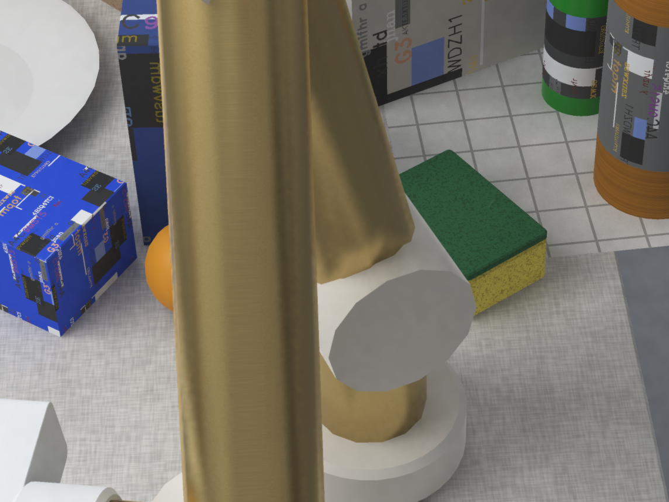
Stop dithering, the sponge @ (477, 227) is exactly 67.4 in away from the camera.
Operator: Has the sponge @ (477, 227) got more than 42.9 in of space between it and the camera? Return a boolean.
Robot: True
